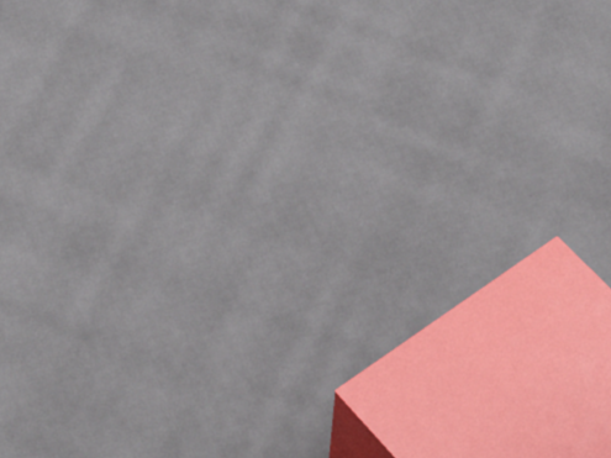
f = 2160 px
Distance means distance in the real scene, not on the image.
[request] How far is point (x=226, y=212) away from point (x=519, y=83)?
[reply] approximately 0.054 meters
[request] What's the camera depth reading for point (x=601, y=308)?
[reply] approximately 0.291 meters
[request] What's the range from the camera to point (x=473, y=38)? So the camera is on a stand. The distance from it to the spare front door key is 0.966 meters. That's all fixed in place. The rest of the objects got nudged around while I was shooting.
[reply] approximately 0.363 meters
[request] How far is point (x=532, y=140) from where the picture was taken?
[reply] approximately 0.352 meters
